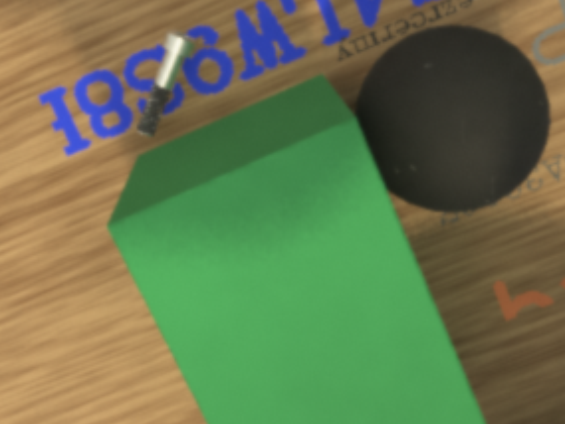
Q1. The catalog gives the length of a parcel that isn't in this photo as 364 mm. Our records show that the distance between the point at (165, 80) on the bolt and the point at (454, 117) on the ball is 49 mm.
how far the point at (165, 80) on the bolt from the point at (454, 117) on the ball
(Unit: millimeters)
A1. 49 mm

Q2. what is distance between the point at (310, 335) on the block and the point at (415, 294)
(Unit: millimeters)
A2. 15 mm

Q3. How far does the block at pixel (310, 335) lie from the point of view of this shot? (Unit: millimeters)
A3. 116 mm

